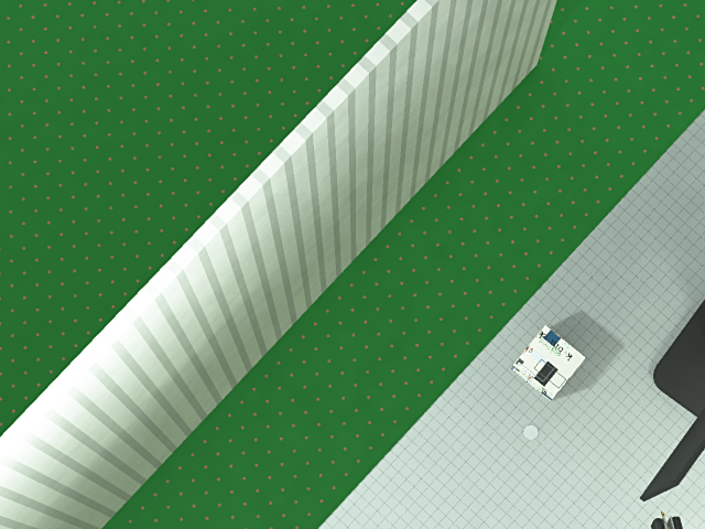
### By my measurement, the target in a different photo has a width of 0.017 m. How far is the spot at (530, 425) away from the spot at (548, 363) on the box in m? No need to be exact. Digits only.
0.1

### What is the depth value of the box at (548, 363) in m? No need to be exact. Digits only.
3.1

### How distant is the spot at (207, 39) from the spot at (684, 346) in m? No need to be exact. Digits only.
1.3

